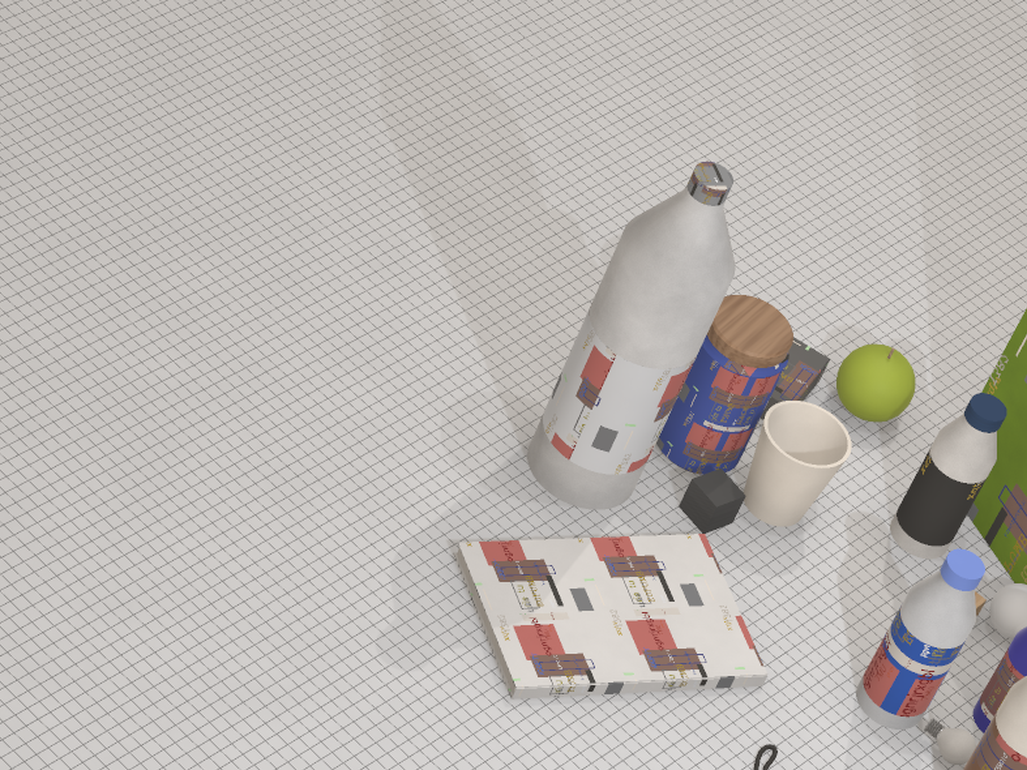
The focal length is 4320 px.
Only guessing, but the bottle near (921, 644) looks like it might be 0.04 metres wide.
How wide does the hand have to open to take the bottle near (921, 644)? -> Roughly 0.05 metres
